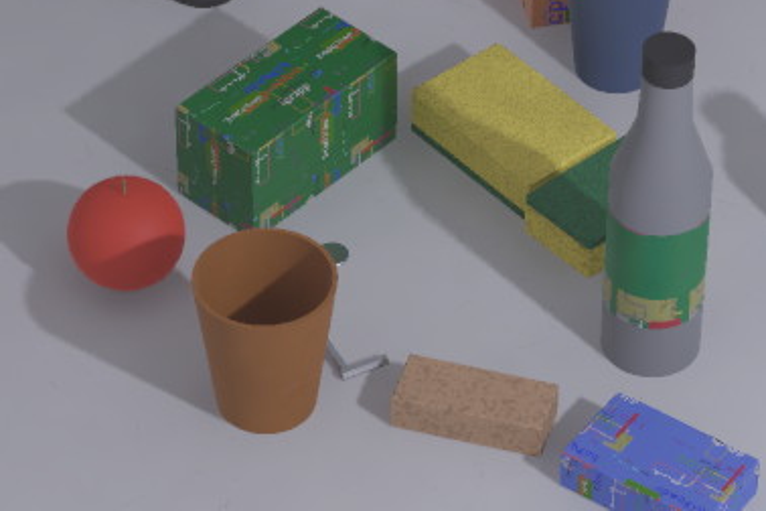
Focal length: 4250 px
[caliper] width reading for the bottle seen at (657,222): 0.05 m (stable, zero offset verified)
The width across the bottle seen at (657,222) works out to 0.05 m.
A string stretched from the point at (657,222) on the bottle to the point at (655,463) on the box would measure 0.12 m.
